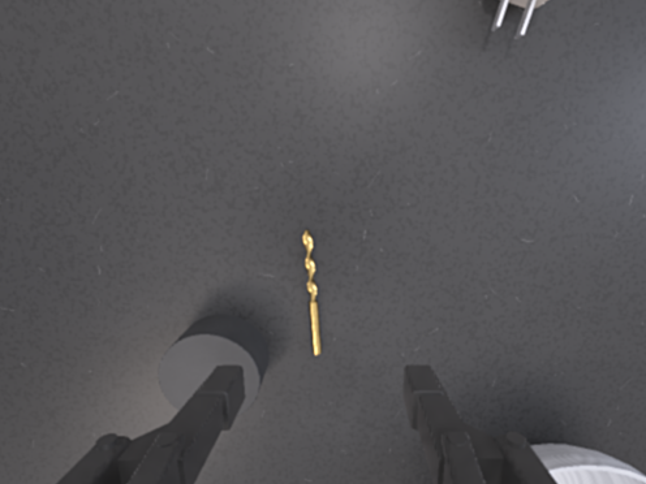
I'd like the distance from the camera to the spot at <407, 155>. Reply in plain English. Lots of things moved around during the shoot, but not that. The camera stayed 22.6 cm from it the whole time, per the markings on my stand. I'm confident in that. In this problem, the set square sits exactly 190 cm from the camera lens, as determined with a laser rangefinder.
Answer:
22.6 cm.
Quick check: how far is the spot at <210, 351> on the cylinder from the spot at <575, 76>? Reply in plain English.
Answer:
28.6 cm
